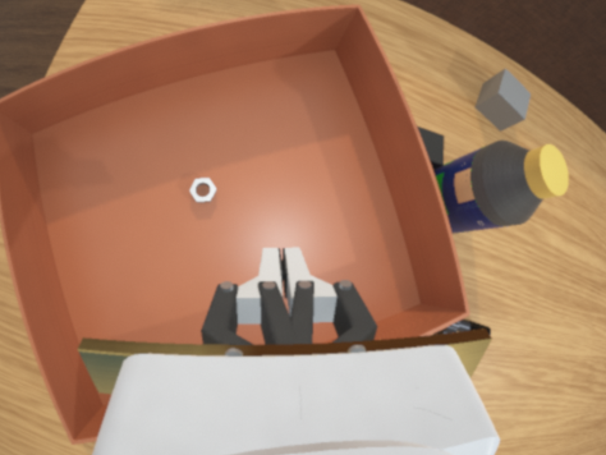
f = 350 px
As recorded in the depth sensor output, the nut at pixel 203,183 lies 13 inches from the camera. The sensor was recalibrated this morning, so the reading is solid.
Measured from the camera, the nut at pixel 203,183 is 13 inches away.
